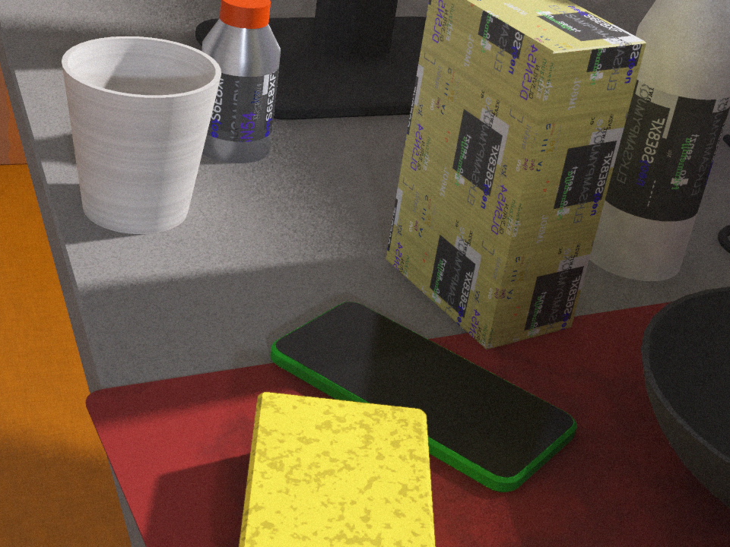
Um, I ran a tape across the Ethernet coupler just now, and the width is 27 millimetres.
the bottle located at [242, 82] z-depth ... 761 millimetres
